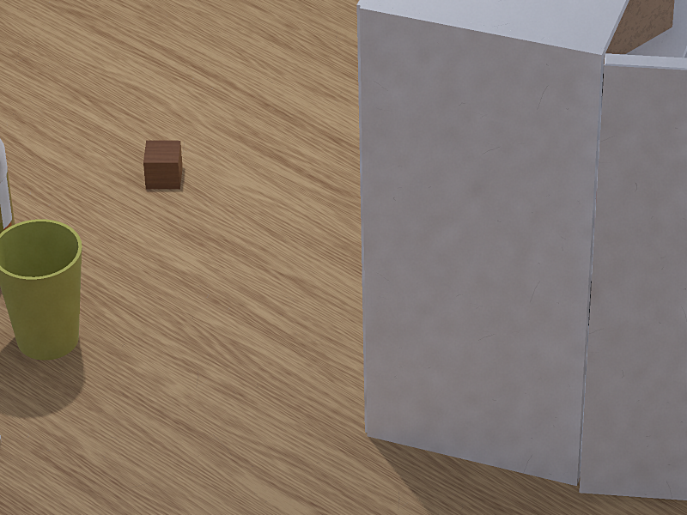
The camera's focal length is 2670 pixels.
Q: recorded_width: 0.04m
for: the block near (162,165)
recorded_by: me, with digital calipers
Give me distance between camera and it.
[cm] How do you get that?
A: Physical size: about 4.0 cm, as given
Endpoints: (143, 165), (182, 165)
Size in the image = 182 - 143 = 39 px
Depth = focal length * physical size / size in the image = 2670 * 4.0 / 39 = 273.8 cm
